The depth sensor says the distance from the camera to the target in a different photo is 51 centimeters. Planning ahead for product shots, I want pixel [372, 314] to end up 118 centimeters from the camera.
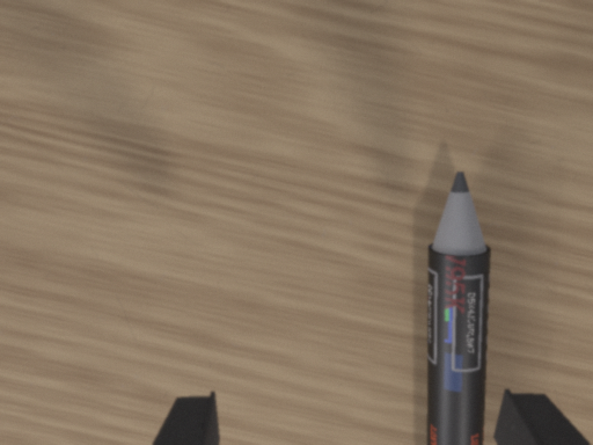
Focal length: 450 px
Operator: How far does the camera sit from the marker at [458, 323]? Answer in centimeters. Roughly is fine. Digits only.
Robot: 14
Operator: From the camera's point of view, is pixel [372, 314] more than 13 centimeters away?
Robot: yes
